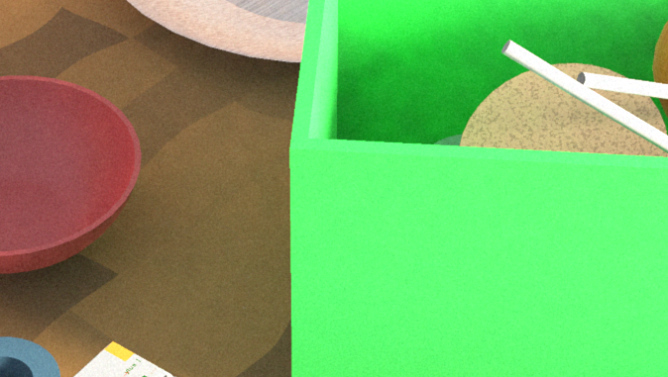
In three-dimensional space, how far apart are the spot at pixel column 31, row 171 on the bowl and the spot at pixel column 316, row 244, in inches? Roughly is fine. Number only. 10
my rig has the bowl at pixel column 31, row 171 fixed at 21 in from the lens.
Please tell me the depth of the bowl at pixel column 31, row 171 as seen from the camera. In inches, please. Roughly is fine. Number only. 21
